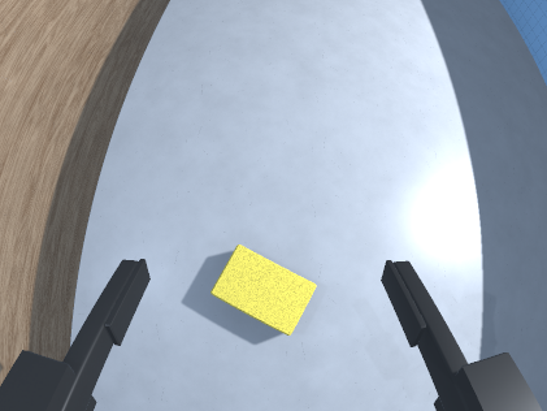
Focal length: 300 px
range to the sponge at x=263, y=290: 34.5 cm
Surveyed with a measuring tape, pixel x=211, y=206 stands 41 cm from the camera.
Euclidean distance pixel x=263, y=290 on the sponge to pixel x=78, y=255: 62.1 cm
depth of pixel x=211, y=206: 41 cm
